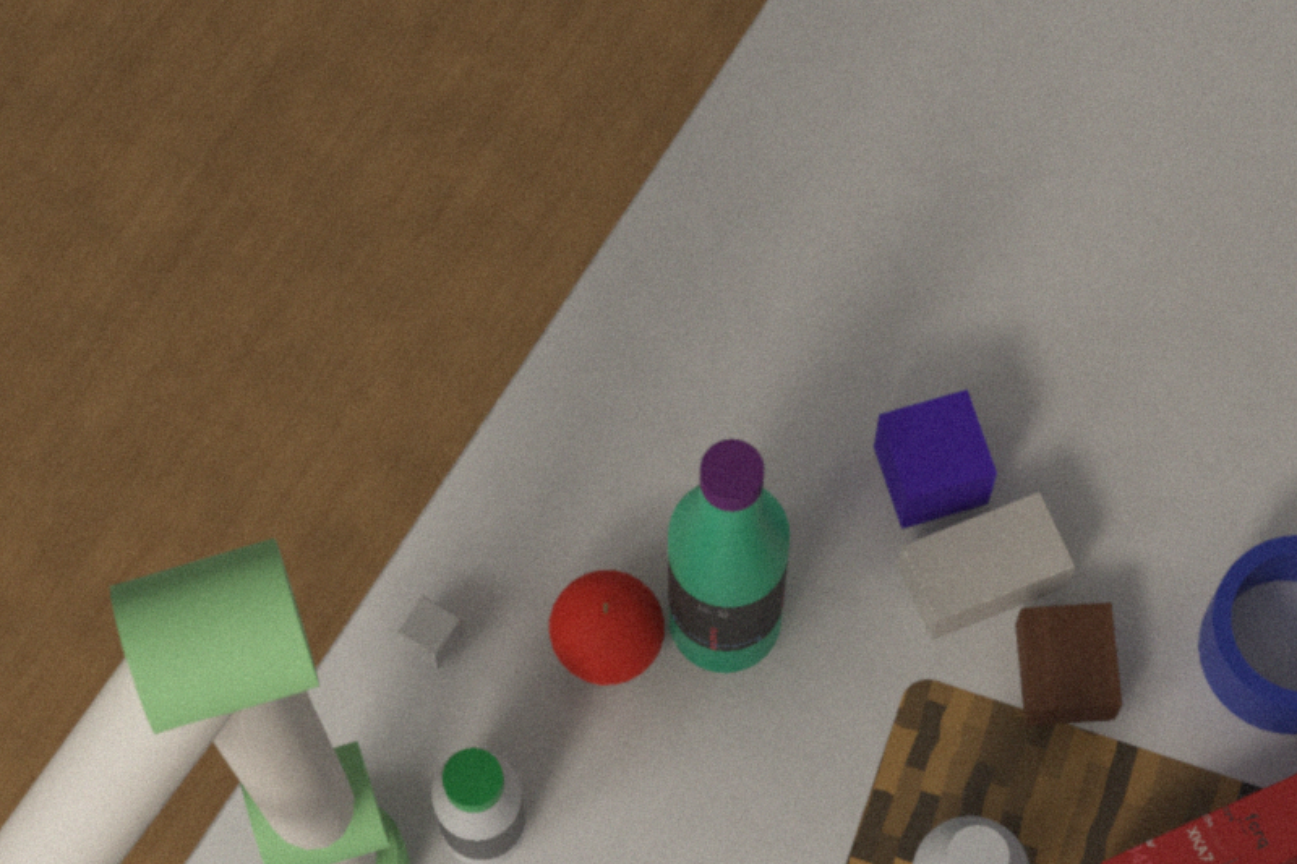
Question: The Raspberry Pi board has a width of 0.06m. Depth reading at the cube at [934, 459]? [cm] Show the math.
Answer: Real size ≈ 5.6 cm
Opposite edges: (883, 473), (986, 444)
Apparent size = √((986 - 883)² + (473 - 444)²) = 107 px
Focal length ≈ 3170 px
Depth = focal length × real size / apparent size = 3170 × 5.6 / 107 = 165.9 cm
